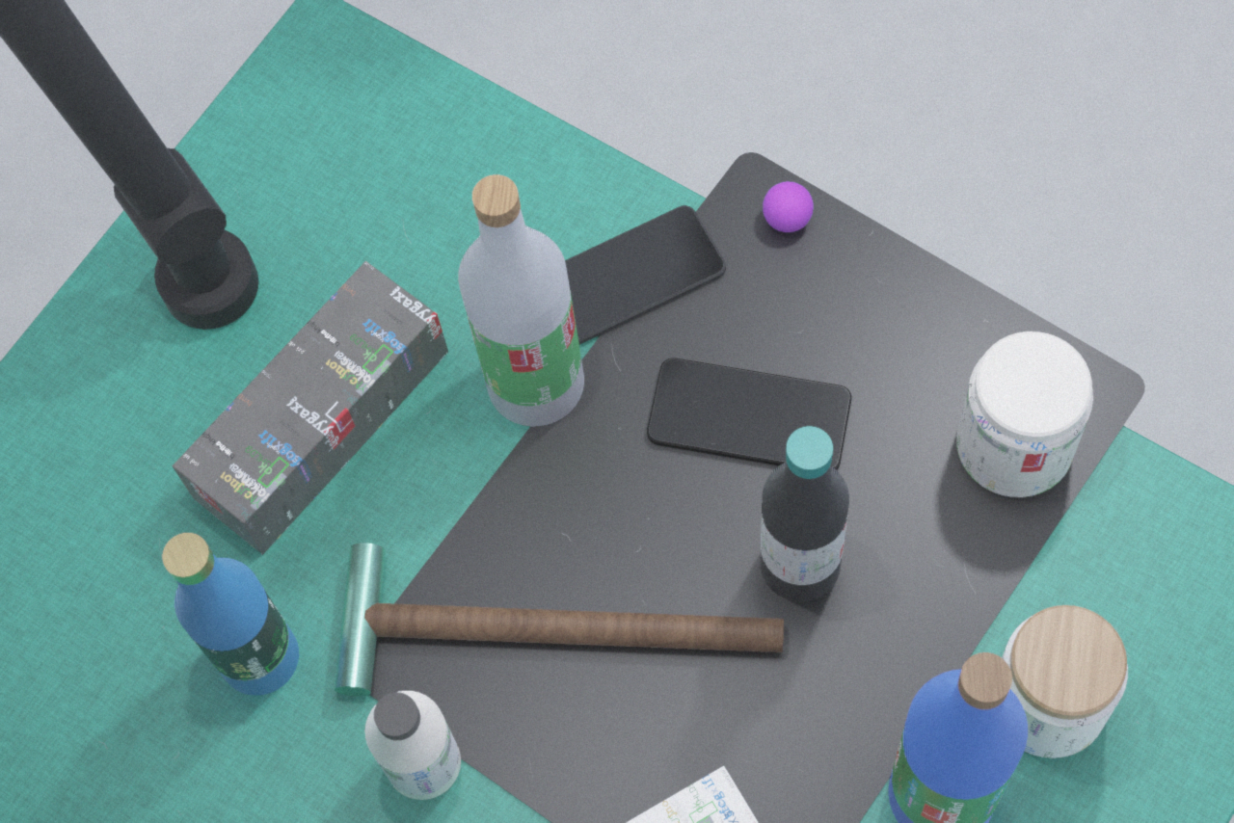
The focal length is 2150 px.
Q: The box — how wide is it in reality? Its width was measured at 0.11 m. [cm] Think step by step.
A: True span ≈ 11.0 cm (given)
So the width is 11.0 cm.
